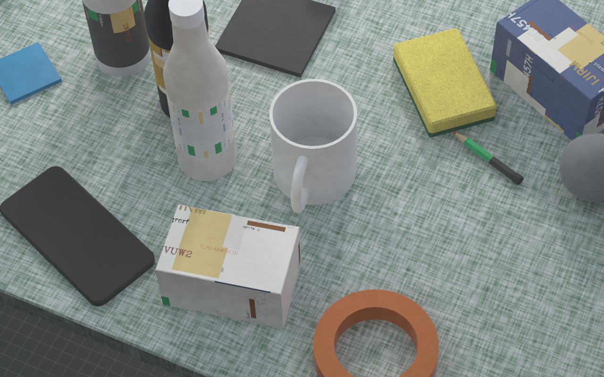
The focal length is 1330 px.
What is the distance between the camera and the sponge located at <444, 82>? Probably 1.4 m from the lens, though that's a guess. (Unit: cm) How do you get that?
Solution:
Real span ~ 7.7 cm
Endpoints: (410, 97), (477, 66)
Span in pixels = sqrt((477 - 410)**2 + (97 - 66)**2) = 74 px
Depth = focal length * real span / span in pixels = 1330 * 7.7 / 74 = 138.4 cm
